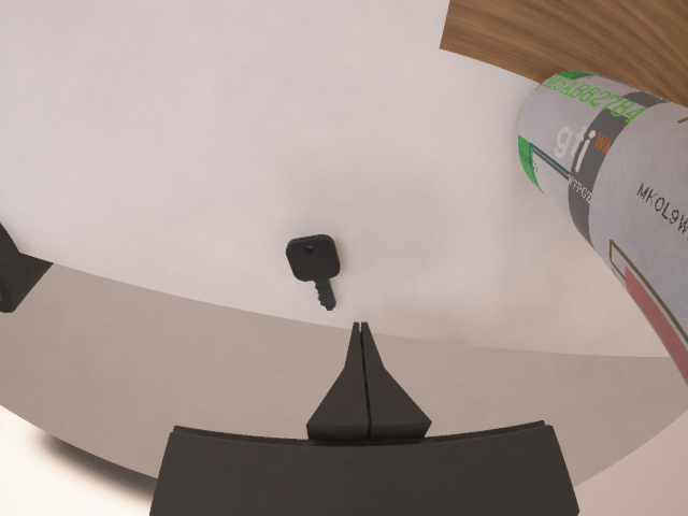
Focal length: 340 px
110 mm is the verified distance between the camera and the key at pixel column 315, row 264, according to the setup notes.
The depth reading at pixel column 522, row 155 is 80 mm.
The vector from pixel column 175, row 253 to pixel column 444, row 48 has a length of 108 mm.
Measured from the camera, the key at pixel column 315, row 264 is 110 mm away.
